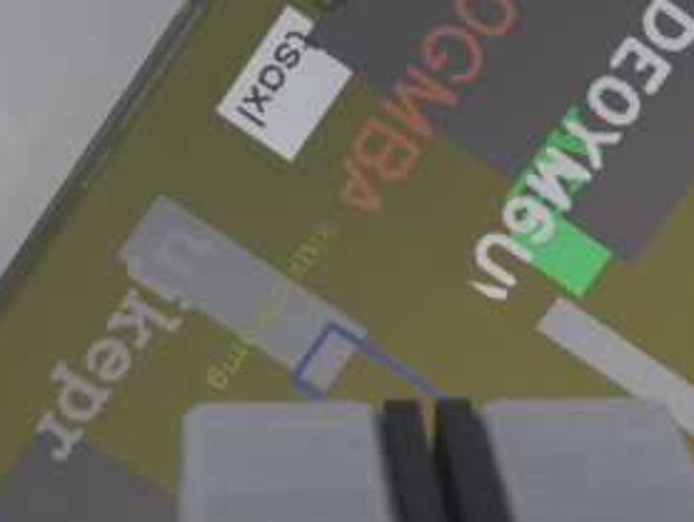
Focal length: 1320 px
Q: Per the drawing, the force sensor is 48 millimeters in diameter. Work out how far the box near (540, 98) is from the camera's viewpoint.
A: In camera coordinates, the box near (540, 98) has a depth of 258 millimeters.
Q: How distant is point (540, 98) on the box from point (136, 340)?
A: The distance from point (540, 98) on the box to point (136, 340) is 91 millimeters.
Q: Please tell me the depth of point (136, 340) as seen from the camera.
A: Along the camera's viewing axis, point (136, 340) is 254 millimeters out.
